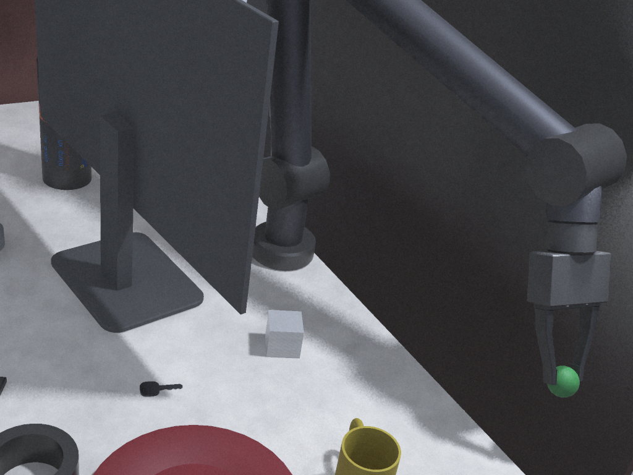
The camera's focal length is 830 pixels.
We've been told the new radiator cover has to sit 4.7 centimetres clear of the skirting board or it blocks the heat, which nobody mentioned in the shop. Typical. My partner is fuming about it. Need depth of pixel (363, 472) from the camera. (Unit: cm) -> 95.4 centimetres
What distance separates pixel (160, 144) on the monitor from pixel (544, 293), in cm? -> 52.7 centimetres
